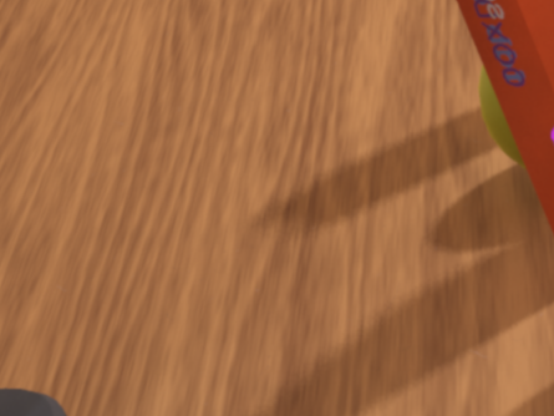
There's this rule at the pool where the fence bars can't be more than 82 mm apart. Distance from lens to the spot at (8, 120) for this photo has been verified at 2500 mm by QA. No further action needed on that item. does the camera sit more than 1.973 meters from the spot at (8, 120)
Yes.

